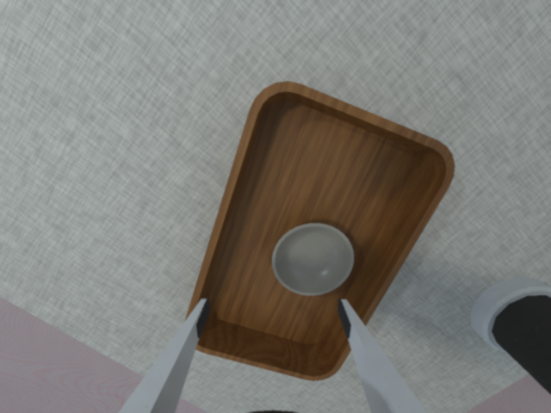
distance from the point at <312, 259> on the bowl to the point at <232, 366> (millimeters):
185
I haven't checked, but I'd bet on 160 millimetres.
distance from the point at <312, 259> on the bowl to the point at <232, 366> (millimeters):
185
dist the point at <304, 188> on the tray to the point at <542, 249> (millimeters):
267
